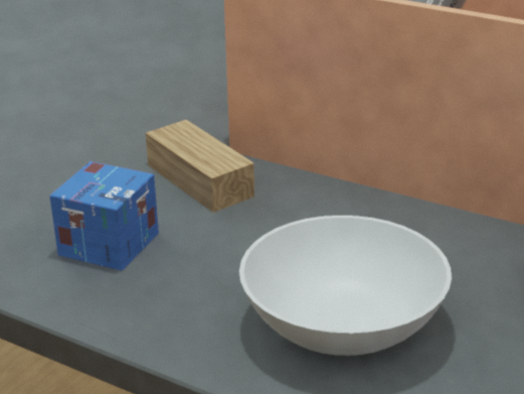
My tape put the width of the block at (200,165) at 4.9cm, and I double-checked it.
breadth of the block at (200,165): 4.9cm
